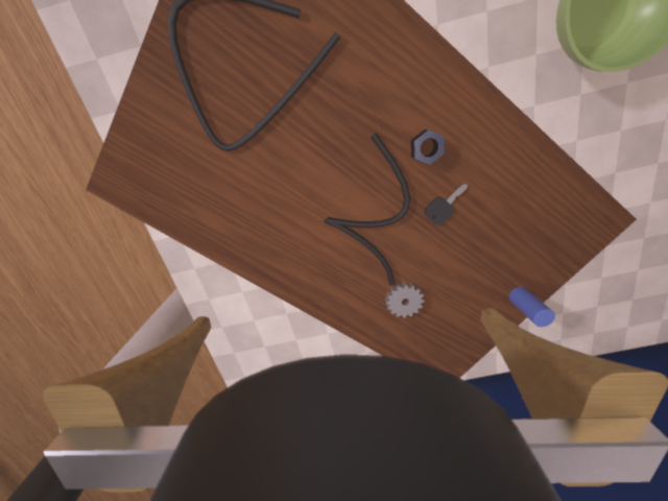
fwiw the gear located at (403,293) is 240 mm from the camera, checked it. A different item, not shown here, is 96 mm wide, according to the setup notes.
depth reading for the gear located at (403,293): 240 mm.
